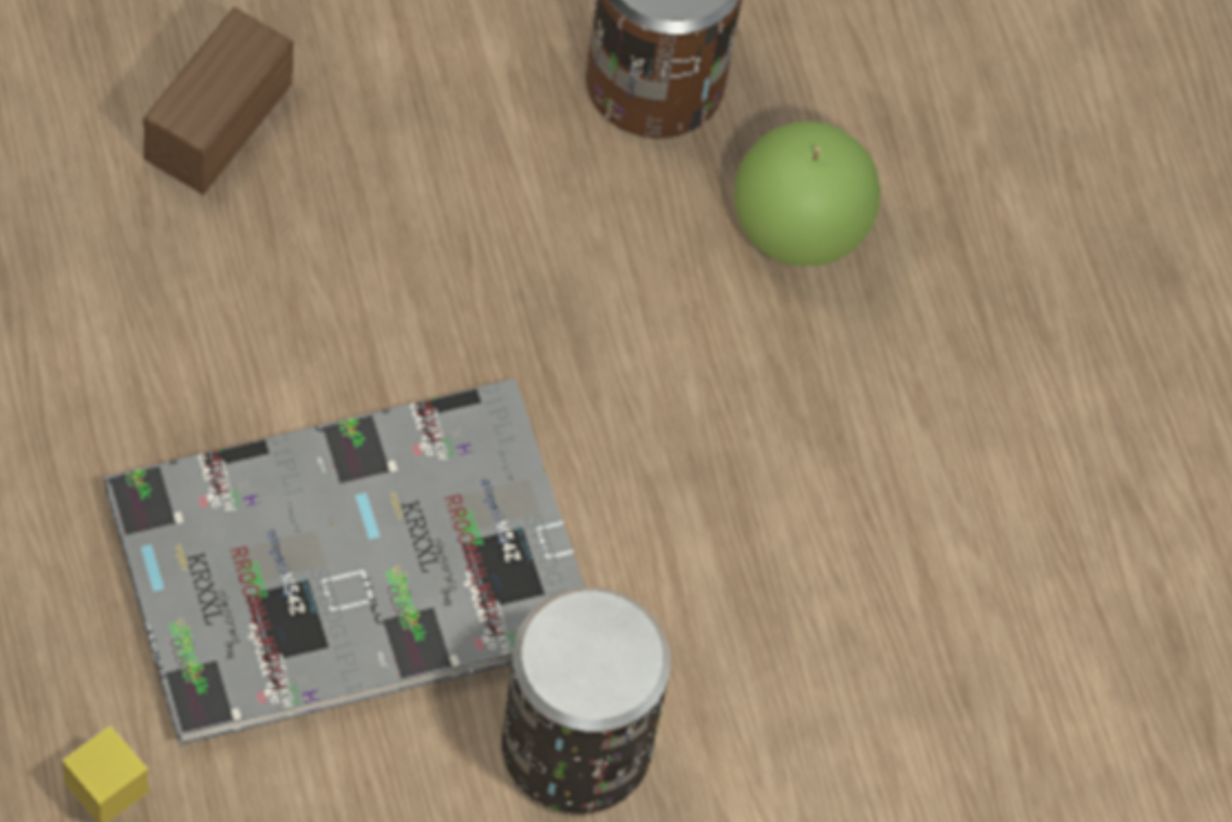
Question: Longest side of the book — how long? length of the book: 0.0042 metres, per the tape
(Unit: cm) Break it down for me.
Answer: 0.0042 metres can't be right, so I'll go by the picture.
Distance from the camera ≈ 222.3 cm
Edges: (142, 611), (558, 508)
Size in the image = √((558 - 142)² + (611 - 508)²) = 429 px
Focal length ≈ 4460 px
Real size = distance from the camera × size in the image / focal length = 222.3 × 429 / 4460 = 21.4 cm
